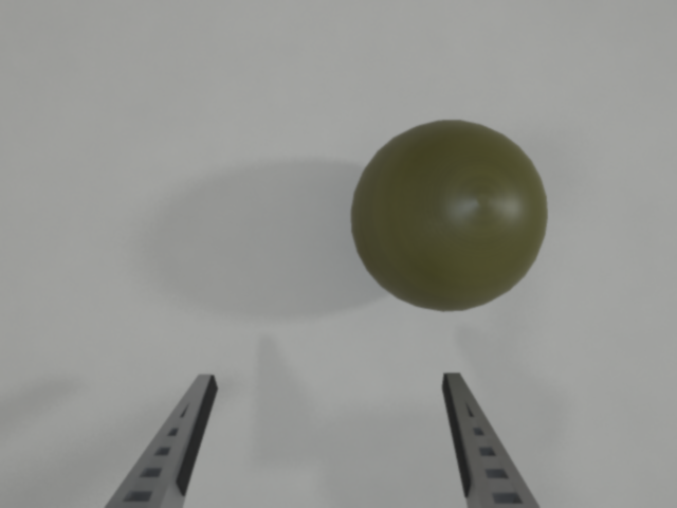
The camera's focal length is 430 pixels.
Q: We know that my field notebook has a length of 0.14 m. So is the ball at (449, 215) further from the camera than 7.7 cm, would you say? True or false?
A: True.
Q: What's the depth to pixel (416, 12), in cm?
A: 19.4
